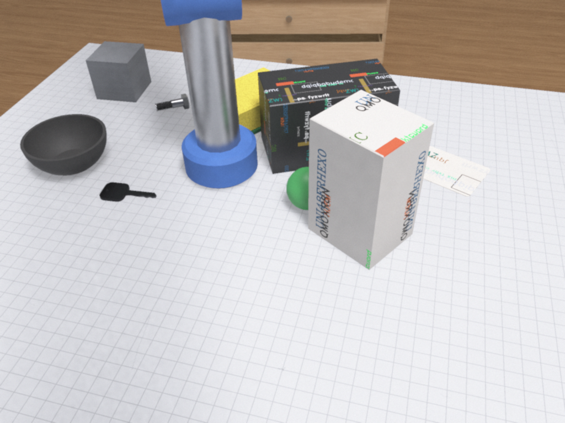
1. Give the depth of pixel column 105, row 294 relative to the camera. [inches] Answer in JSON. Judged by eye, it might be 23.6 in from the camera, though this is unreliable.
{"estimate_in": 17.1}
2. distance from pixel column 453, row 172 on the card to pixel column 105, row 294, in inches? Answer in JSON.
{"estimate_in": 13.7}
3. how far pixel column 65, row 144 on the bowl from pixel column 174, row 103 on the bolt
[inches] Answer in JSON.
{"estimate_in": 5.2}
